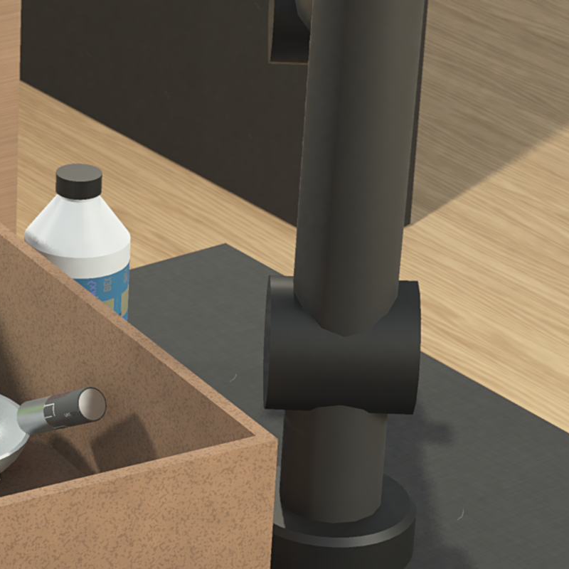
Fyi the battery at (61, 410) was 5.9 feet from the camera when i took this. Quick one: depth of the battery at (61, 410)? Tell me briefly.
Depth: 5.9 feet.
